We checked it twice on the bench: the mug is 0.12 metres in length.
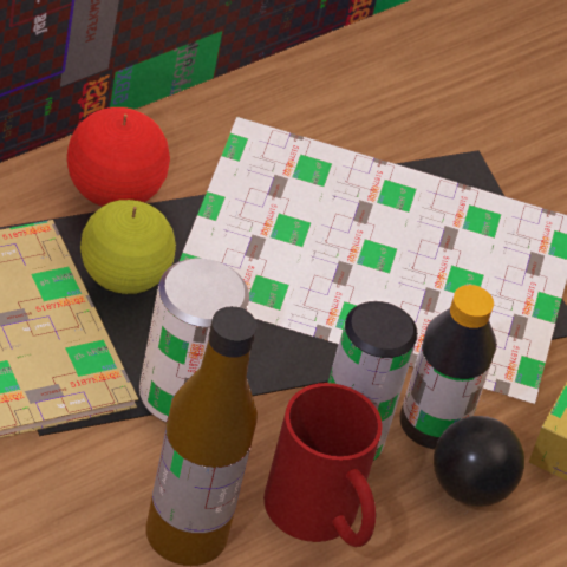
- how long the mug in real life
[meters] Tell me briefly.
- Along its longest axis, the mug measures 0.12 metres.
